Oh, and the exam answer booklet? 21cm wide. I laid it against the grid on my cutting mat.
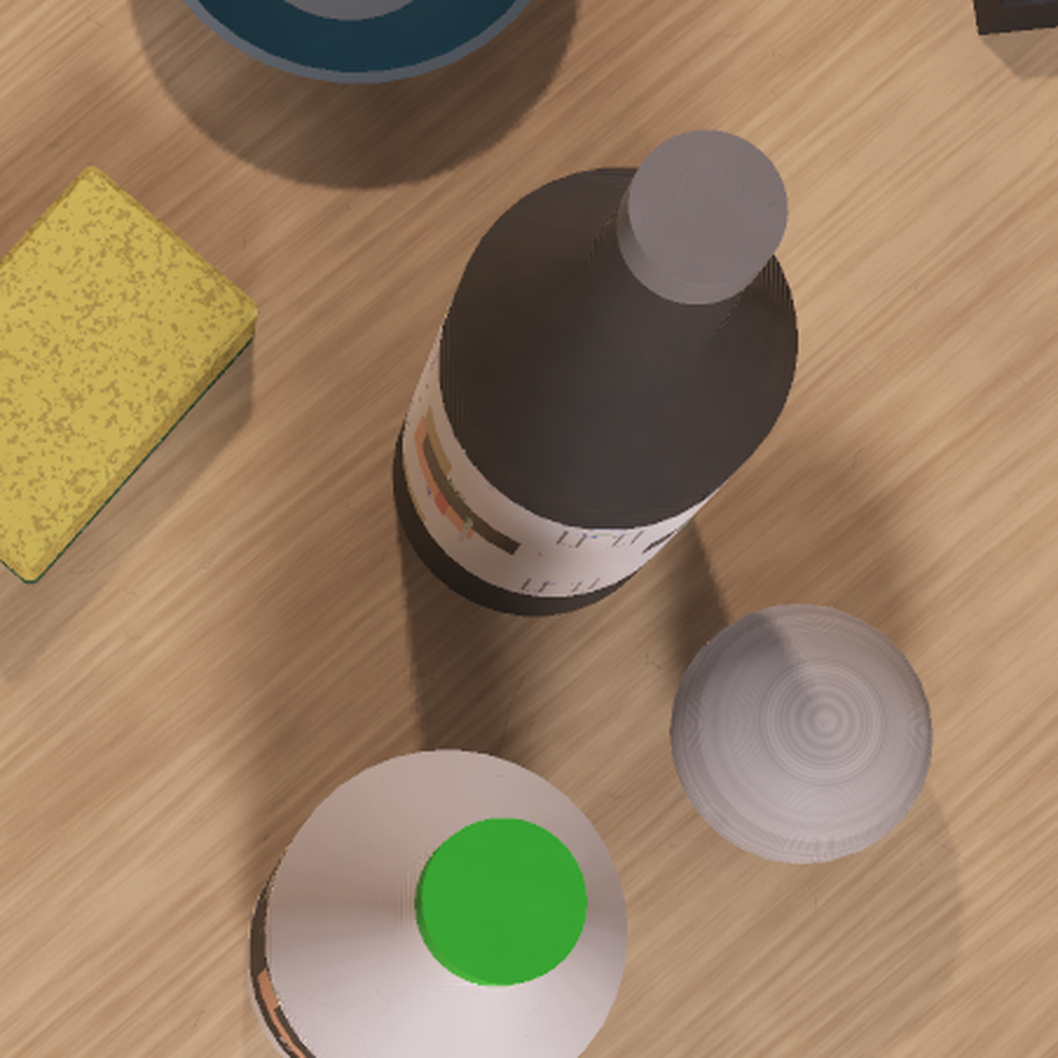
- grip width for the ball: 6.5cm
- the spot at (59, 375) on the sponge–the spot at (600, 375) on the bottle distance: 22.7cm
